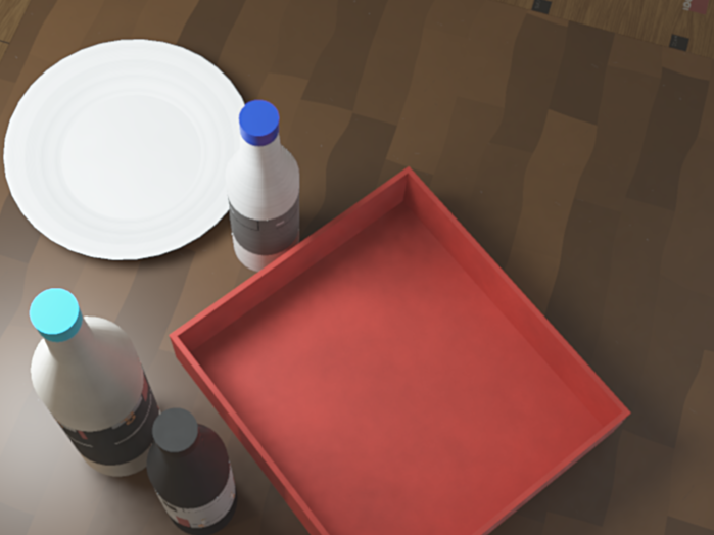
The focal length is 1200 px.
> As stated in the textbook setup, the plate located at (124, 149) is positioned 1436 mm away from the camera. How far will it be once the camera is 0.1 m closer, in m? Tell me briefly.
It works out to 1.336 m.
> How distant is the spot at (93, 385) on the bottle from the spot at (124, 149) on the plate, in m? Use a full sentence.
Going straight from the spot at (124, 149) on the plate to the spot at (93, 385) on the bottle covers 0.464 m.
